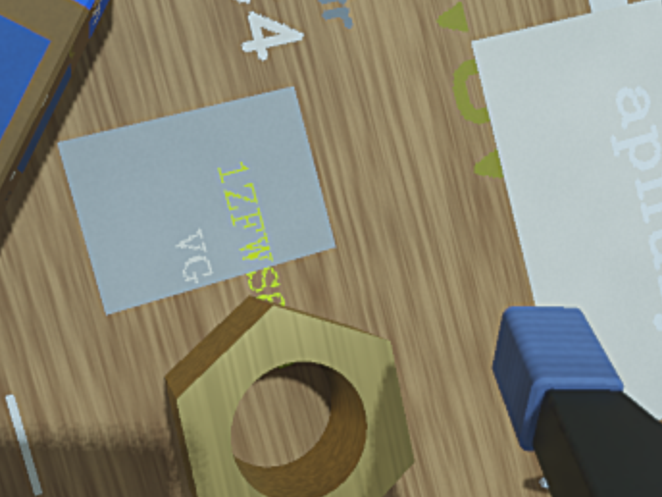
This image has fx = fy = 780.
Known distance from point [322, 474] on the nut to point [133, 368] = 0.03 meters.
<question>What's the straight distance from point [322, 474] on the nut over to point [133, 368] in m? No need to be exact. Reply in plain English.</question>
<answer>Straight line: 0.03 meters.</answer>
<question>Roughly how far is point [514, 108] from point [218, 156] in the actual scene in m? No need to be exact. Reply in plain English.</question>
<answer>0.05 meters</answer>
